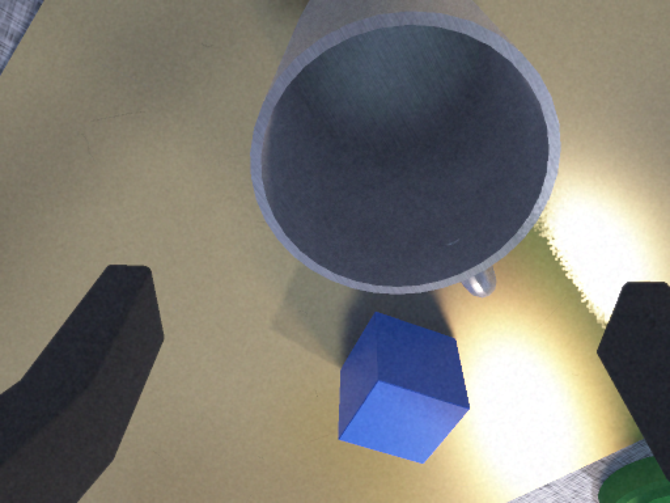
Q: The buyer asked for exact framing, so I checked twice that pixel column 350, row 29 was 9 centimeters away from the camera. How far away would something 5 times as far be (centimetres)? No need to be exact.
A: 45
